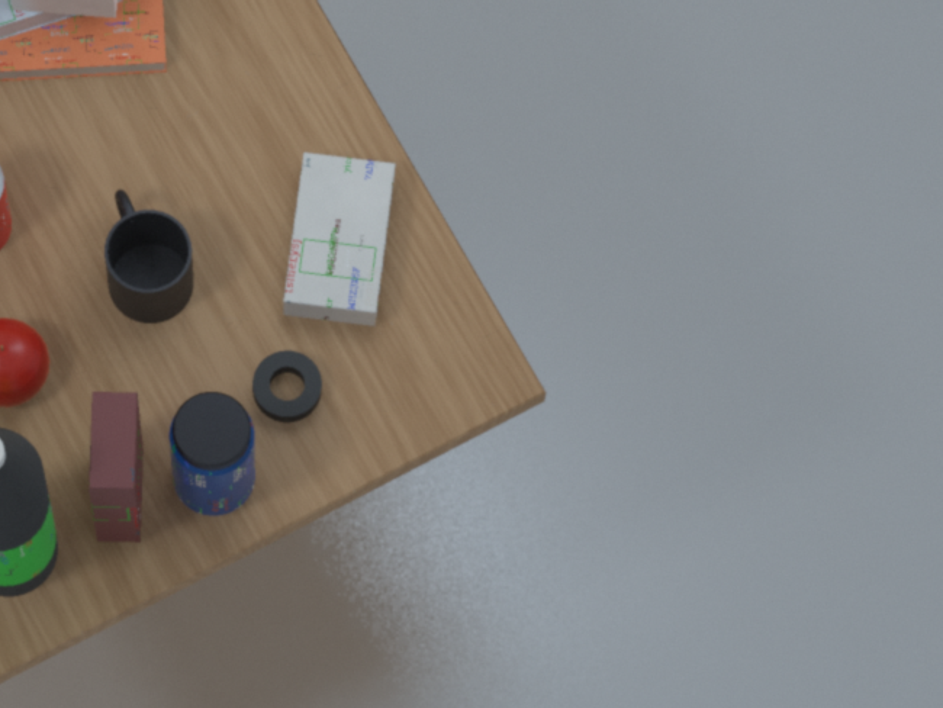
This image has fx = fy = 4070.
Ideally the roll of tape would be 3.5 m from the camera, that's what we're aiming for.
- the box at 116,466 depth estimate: 3.5 m
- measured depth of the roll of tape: 3.7 m
